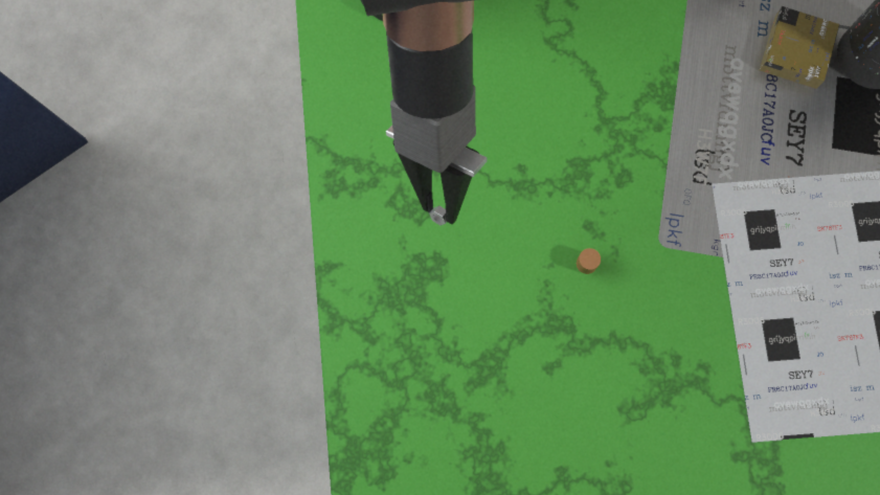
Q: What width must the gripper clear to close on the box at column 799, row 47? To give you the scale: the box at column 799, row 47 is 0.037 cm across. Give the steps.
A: 0.037 cm can't be right, so I'll go by the picture.
Depth ≈ 112.5 cm
Edges: (769, 38), (829, 56)
Span in the image = √((829 - 769)² + (56 - 38)²) = 63 px
Focal length ≈ 930 px
Actual span = depth · span in the image / focal length = 112.5 · 63 / 930 = 7.6 cm
